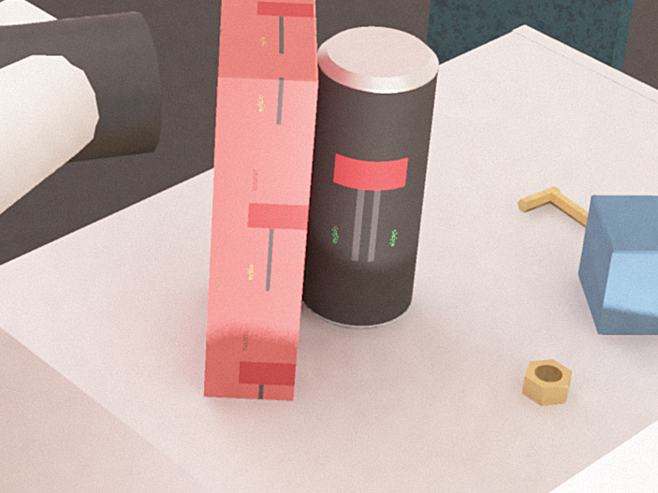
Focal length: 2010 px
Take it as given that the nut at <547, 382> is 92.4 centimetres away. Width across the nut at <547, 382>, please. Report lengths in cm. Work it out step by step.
Depth = 92.4 cm, as given
Endpoints: (524, 378), (569, 386)
Size in the image = sqrt((569 - 524)**2 + (386 - 378)**2) = 46 px
Physical size = depth * size in the image / focal length = 92.4 * 46 / 2010 = 2.1 cm
